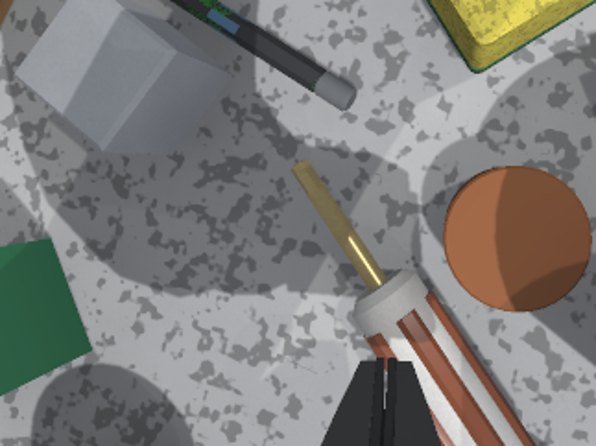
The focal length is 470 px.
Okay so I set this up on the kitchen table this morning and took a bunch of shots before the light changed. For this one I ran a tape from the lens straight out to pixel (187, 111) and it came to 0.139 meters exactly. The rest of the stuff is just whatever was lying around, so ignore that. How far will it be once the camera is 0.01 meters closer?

That comes to 0.129 meters.

